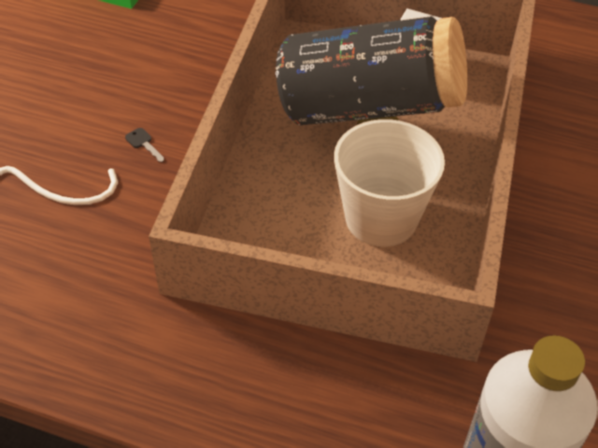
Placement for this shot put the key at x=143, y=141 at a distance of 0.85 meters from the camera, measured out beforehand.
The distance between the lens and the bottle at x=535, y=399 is 0.54 meters.
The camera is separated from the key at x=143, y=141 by 0.85 meters.
